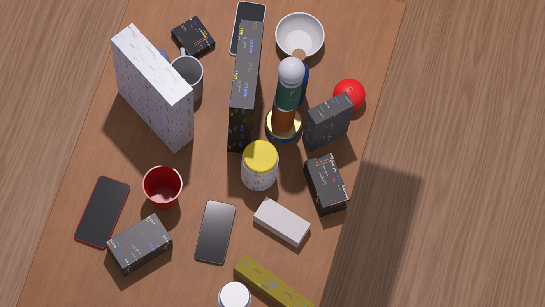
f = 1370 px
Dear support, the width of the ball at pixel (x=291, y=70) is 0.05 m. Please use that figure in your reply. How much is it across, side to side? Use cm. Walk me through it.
Real size ≈ 5.0 cm (from the question)
No estimate is needed, so the answer is 5.0 cm.
